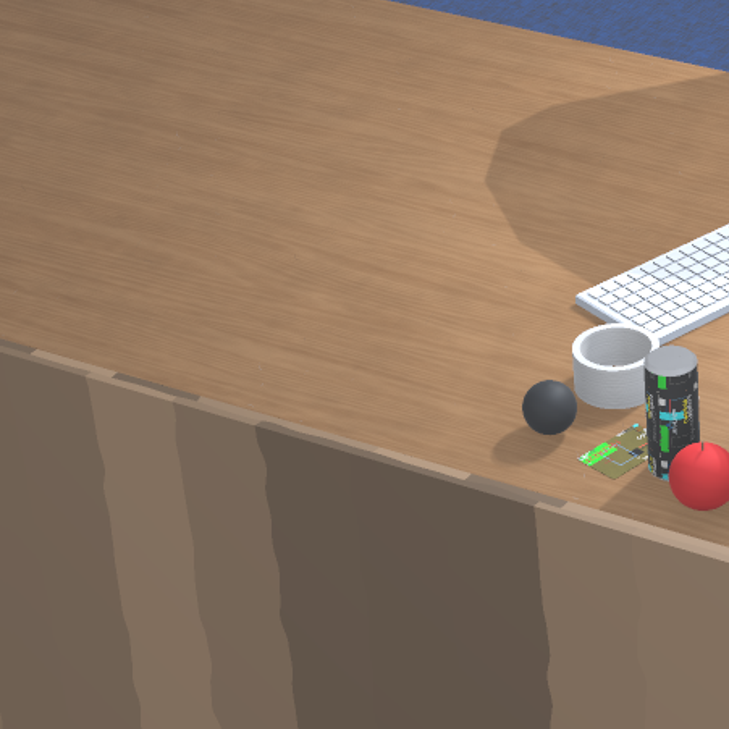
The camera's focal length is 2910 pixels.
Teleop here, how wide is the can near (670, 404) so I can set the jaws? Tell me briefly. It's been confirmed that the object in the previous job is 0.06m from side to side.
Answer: 0.05m wide.
